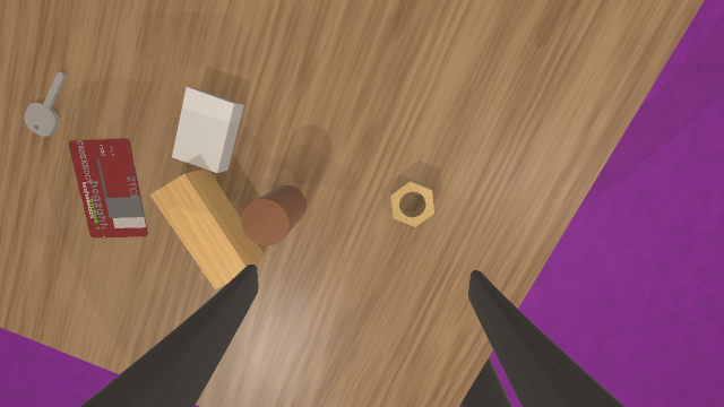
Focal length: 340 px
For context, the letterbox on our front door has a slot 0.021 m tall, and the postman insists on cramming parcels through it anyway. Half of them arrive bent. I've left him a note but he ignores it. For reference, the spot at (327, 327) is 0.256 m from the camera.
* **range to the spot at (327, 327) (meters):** 0.256
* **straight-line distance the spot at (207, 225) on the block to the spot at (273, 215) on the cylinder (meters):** 0.052
